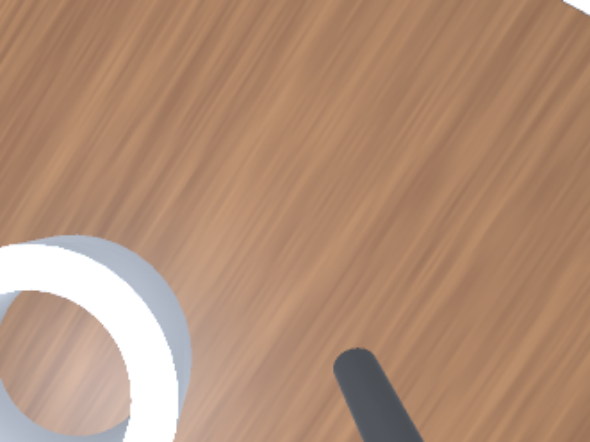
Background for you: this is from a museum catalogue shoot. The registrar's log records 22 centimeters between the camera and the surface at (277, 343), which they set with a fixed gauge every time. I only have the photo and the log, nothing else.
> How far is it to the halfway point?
11 centimeters
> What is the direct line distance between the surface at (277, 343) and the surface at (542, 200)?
12.5 centimeters
